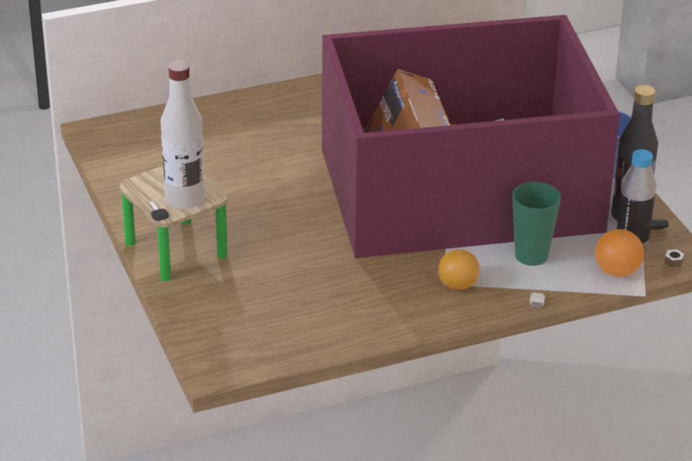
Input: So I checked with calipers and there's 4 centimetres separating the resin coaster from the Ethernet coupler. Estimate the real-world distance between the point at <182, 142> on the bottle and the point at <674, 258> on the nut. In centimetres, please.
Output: I'd say 77 centimetres.
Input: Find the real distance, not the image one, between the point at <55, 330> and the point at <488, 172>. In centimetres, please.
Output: Approximately 143 centimetres.
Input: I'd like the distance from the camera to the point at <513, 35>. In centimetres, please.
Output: I'd estimate 314 centimetres.
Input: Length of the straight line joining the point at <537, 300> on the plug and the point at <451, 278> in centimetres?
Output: About 13 centimetres apart.
